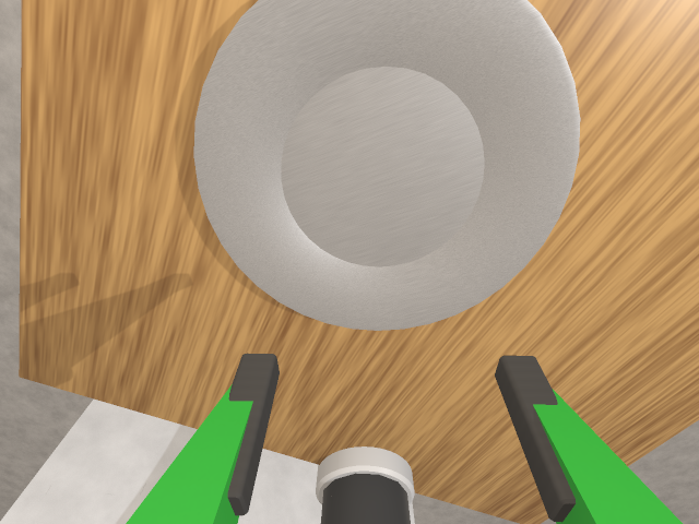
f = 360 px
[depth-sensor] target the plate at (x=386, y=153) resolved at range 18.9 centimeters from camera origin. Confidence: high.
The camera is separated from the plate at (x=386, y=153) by 18.9 centimeters.
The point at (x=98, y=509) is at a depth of 43.5 centimeters.
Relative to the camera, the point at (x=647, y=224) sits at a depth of 21 centimeters.
